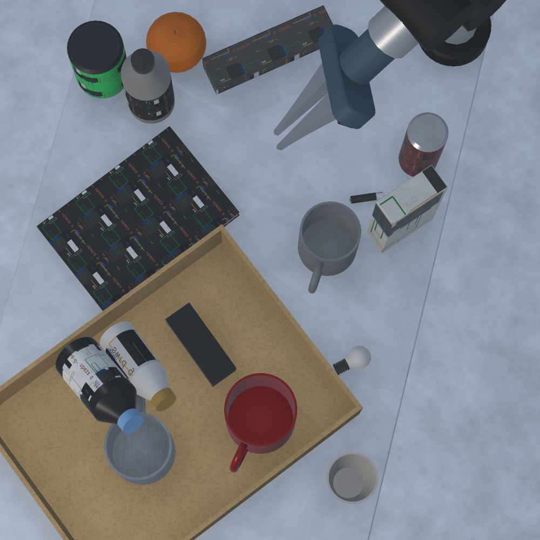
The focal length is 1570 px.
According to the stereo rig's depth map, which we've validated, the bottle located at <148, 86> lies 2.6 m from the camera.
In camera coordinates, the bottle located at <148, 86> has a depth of 2.6 m.
